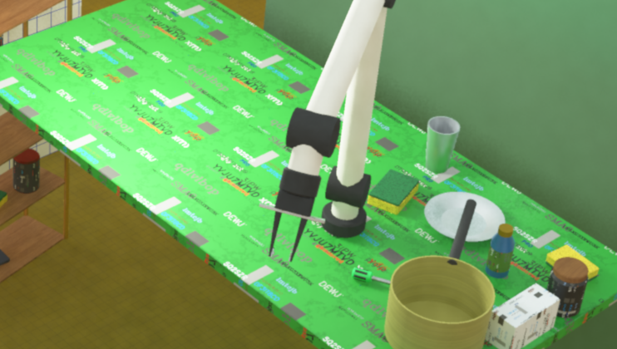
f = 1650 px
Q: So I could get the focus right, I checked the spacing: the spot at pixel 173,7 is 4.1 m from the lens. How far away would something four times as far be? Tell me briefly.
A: Going by the figure you gave, it's 16.4 m.
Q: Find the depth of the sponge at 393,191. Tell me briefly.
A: 3.52 m.
